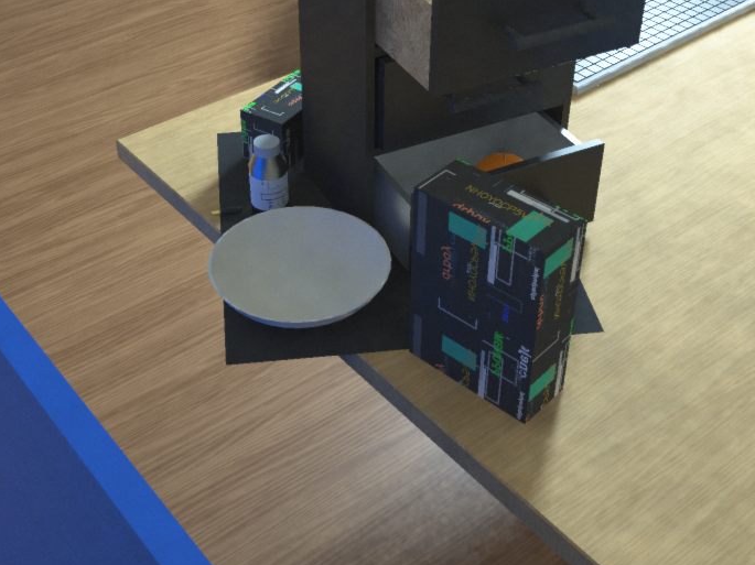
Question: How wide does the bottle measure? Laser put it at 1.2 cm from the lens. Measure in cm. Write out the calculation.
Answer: 1.2 cm can't be right, so I'll go by the picture.
Distance ≈ 124.7 cm
Opposite edges: (249, 175), (286, 173)
Span in the image = √((286 - 249)² + (175 - 173)²) = 37 px
Focal length ≈ 1090 px
True span = distance · span in the image / focal length = 124.7 · 37 / 1090 = 4.2 cm
